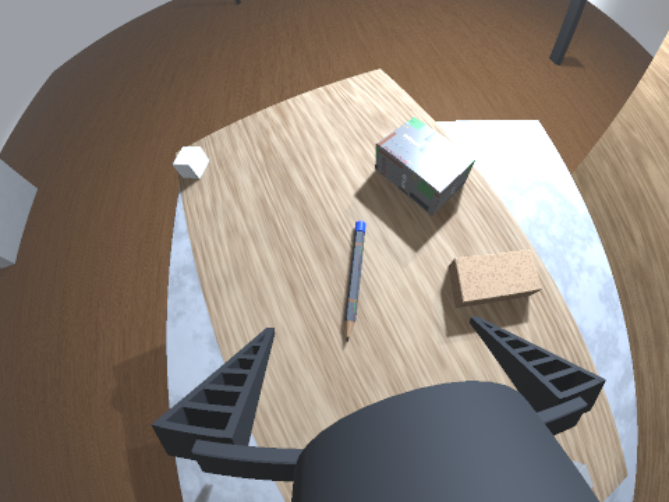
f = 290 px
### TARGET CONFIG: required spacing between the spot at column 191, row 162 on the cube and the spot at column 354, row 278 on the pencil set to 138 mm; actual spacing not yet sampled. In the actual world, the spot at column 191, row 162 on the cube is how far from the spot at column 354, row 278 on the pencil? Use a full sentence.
Going straight from the spot at column 191, row 162 on the cube to the spot at column 354, row 278 on the pencil covers 231 mm.

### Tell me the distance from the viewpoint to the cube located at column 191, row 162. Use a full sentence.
The depth at the cube located at column 191, row 162 is 308 mm.

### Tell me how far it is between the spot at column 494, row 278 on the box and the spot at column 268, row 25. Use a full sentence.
A straight line from the spot at column 494, row 278 on the box to the spot at column 268, row 25 would be 2288 mm long.

